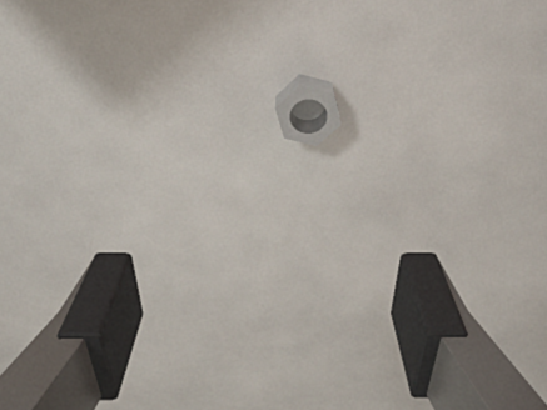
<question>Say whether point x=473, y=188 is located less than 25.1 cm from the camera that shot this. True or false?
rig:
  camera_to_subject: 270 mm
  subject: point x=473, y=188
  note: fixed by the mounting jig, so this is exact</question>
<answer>false</answer>
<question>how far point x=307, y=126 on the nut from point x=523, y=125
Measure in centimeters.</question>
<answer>~11.1 cm</answer>
